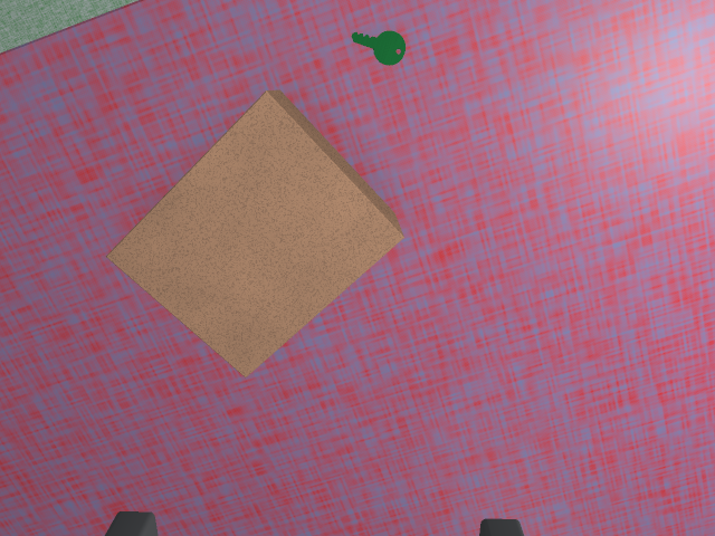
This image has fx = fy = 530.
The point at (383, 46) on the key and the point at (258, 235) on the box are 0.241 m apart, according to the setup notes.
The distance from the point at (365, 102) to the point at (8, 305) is 0.496 m.
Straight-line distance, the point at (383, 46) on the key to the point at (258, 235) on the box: 0.241 m.
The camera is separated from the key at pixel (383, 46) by 0.563 m.
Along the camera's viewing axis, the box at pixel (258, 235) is 0.518 m out.
